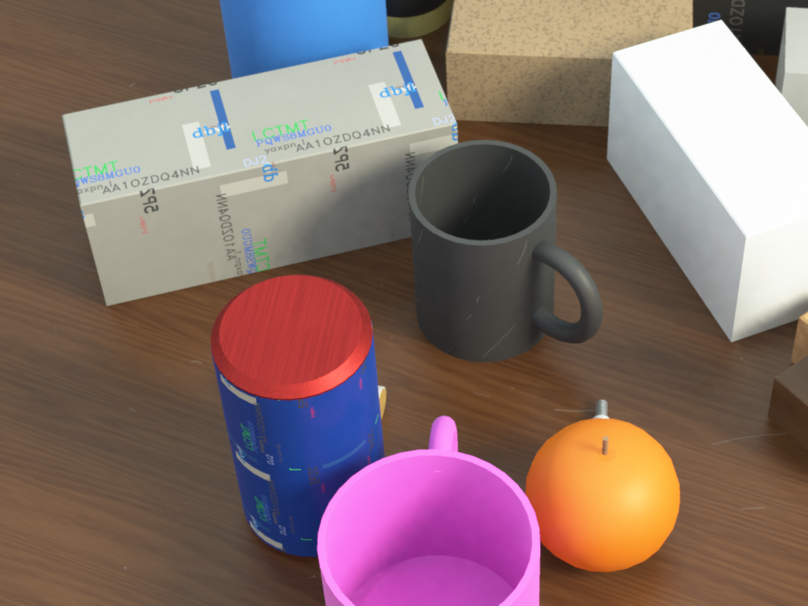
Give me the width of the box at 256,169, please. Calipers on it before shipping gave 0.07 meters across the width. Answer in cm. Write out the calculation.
Physical size = 7.0 cm (as stated)
Answer: 7.0 cm
